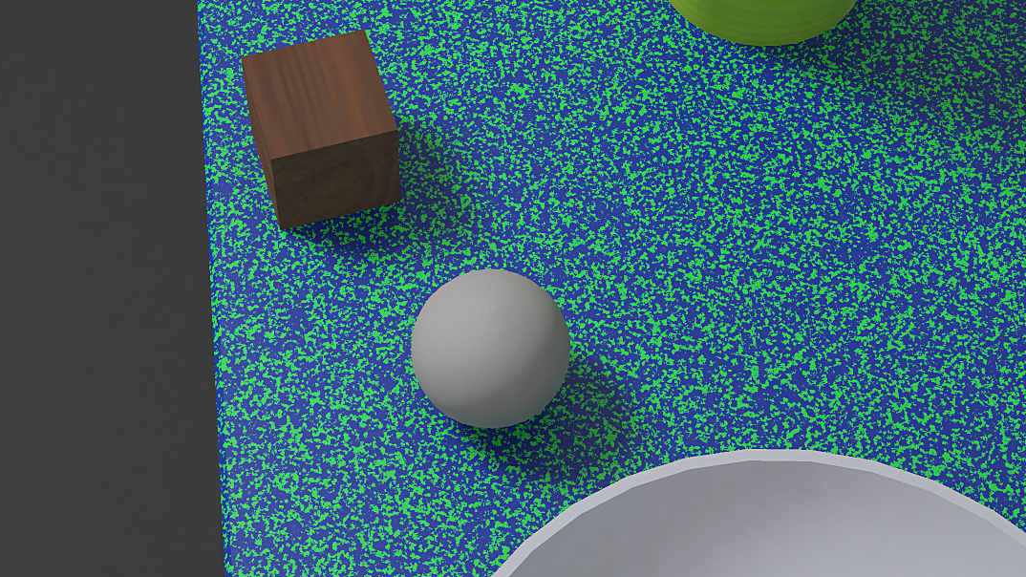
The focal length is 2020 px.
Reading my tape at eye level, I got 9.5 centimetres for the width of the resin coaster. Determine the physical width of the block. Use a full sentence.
Measured across, the block comes to 3.7 centimetres.

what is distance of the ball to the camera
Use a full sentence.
The z-distance from the camera to the ball is 48.4 centimetres.

